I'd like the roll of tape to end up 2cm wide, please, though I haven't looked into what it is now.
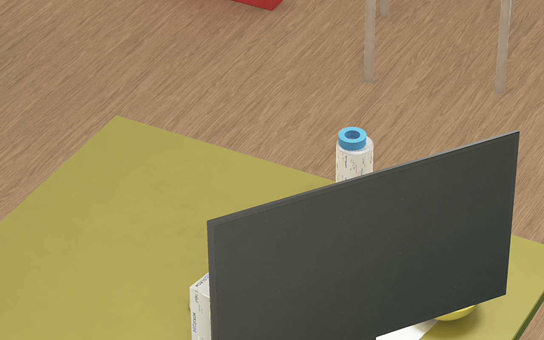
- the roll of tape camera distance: 356cm.
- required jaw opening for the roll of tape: 5cm.
